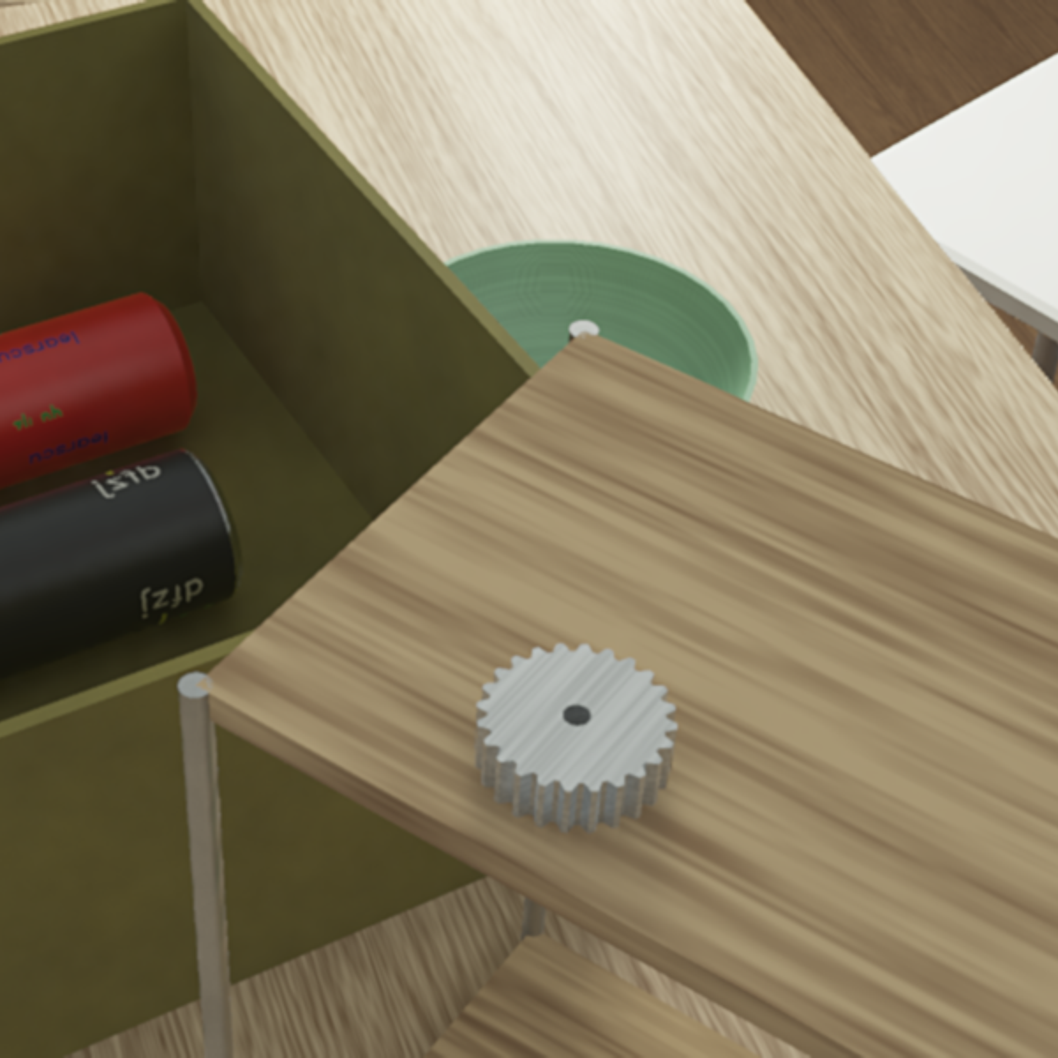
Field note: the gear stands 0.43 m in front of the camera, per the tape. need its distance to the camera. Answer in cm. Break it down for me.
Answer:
Distance from the camera = 43.0 cm (given)
Answer: 43.0 cm
